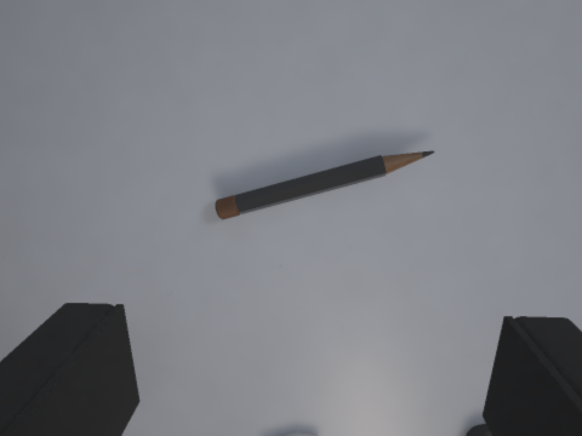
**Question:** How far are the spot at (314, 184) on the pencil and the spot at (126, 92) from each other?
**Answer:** 0.087 m.

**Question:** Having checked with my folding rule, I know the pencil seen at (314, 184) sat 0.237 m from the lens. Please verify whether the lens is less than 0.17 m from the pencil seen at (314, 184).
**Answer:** No.

